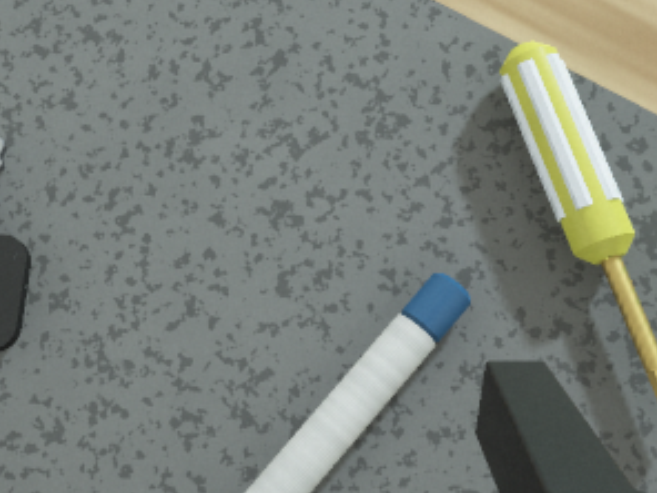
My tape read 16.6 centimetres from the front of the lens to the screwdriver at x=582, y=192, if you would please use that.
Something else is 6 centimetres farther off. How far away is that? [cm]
22.6
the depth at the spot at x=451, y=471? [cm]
16.6
